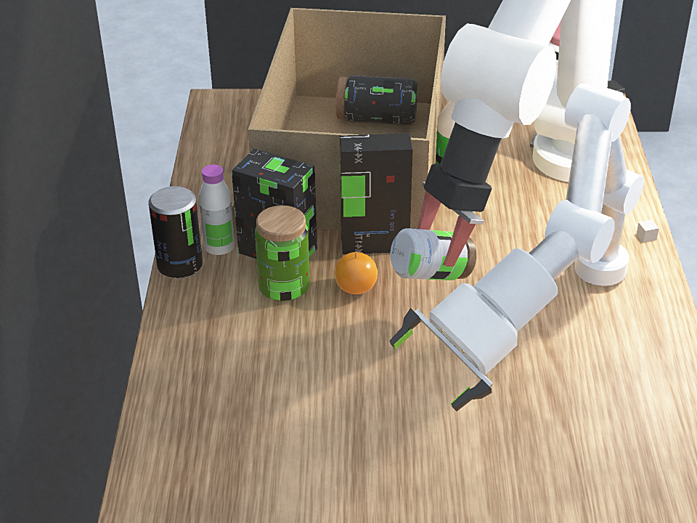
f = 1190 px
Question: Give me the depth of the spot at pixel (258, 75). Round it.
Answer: About 2.5 m

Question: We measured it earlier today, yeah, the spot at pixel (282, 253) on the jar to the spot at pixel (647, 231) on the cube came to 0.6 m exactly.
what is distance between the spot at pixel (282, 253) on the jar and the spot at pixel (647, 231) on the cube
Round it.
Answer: 0.6 m

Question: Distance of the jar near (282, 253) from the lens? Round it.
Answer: About 1.8 m

